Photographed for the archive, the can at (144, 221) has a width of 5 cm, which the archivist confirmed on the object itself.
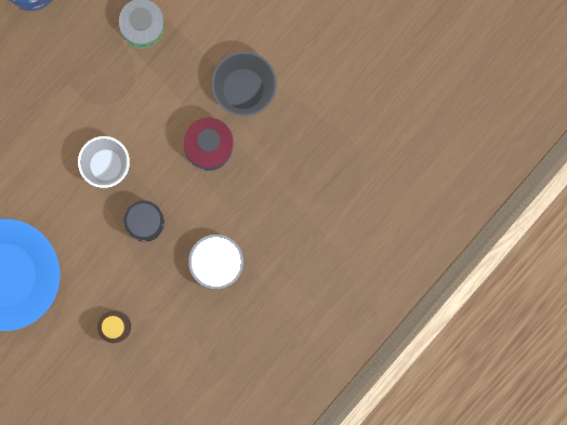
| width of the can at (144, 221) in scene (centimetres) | 5 |
